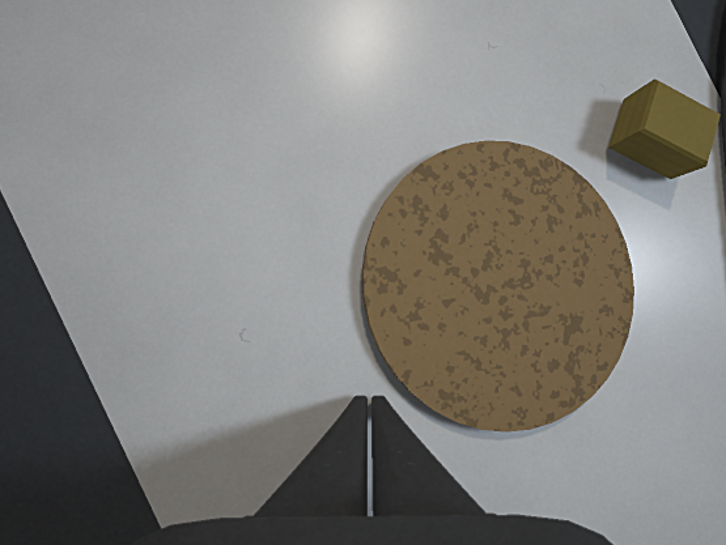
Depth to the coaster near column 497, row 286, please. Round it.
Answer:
0.12 meters
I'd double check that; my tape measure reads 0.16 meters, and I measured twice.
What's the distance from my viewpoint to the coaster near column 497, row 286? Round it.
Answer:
0.16 meters
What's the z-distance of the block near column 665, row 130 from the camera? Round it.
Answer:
0.16 meters
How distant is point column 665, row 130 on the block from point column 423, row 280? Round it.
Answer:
0.12 meters
